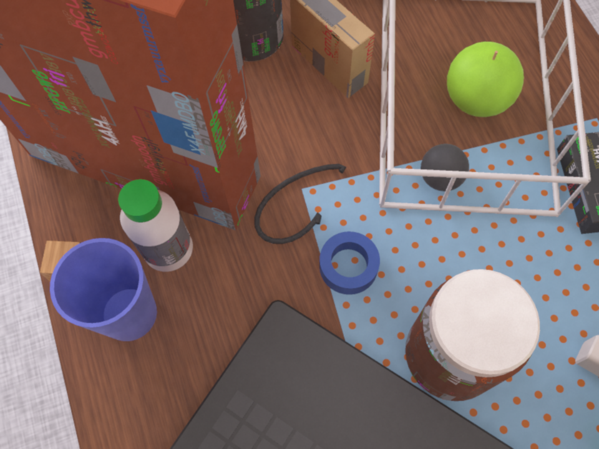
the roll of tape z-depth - 57 cm
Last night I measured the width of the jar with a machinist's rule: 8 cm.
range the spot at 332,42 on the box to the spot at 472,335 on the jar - 31 cm
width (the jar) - 8 cm
